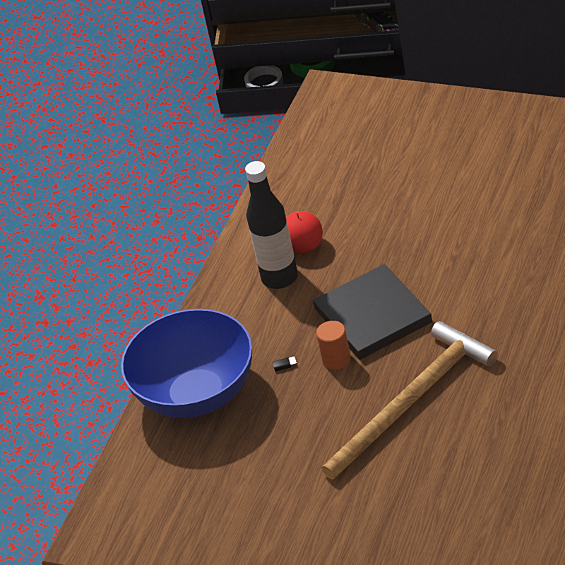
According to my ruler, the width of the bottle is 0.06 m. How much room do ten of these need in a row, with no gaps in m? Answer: 0.6 m
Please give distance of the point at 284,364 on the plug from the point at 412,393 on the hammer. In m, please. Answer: ~0.23 m
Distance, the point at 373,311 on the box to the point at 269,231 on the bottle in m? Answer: ~0.21 m
